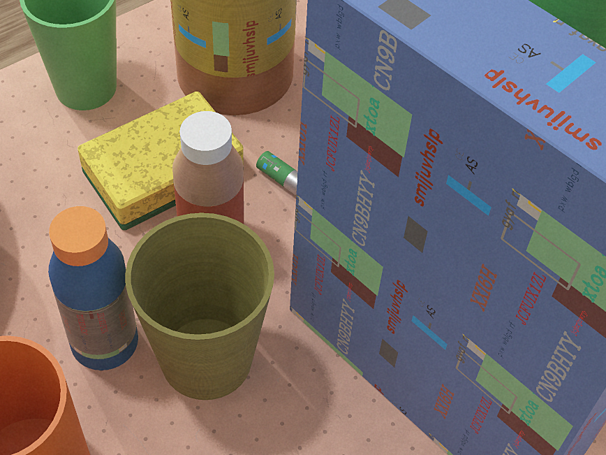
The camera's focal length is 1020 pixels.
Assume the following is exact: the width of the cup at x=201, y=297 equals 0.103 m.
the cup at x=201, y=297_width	0.103 m
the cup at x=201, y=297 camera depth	0.85 m
